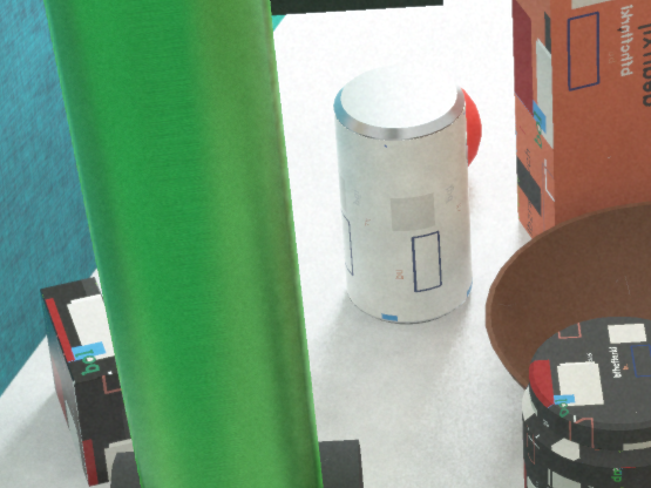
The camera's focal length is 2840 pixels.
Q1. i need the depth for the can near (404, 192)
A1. 1414 millimeters

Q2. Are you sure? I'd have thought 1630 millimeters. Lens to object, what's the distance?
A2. 1414 millimeters

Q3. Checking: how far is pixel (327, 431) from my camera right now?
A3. 1402 millimeters

